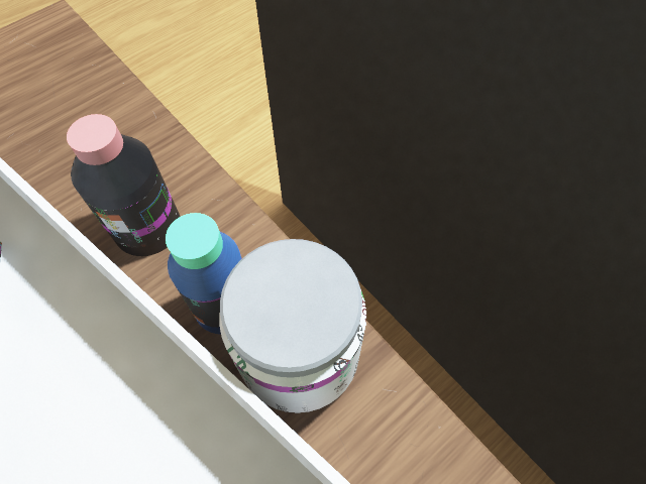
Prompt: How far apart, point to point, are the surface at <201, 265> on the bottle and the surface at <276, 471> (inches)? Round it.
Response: about 6 inches

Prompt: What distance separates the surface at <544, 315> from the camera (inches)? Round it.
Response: about 25 inches

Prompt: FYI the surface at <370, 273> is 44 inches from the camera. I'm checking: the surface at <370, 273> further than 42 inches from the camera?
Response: yes

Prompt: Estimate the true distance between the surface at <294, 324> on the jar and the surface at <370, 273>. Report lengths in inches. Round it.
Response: about 33 inches

